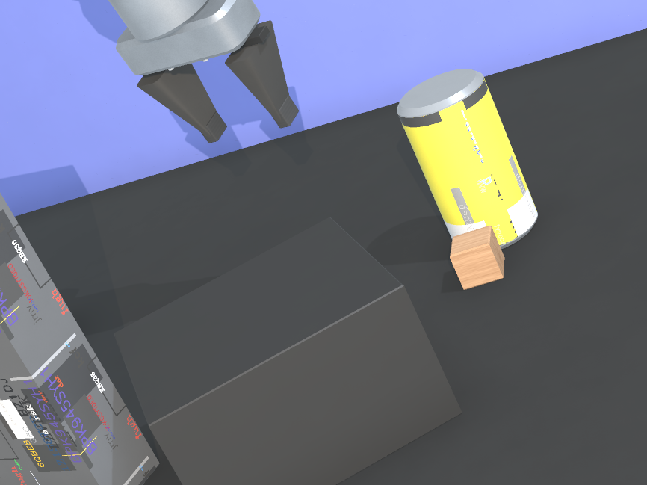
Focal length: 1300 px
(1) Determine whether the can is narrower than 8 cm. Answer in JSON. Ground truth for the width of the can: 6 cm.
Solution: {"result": true}
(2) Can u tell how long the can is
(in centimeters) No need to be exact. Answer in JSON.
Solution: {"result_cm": 12}
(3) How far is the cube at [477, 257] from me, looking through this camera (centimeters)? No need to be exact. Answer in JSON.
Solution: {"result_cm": 83}
